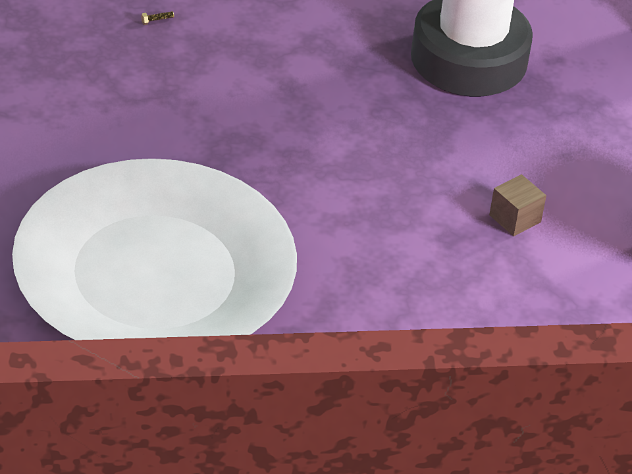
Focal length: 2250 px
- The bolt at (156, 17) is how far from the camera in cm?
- around 166 cm
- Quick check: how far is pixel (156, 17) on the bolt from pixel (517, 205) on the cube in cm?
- around 33 cm
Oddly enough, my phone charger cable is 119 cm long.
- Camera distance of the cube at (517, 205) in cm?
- around 152 cm
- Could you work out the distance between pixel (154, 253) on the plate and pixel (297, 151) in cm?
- around 15 cm
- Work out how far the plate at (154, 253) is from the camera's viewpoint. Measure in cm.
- around 149 cm
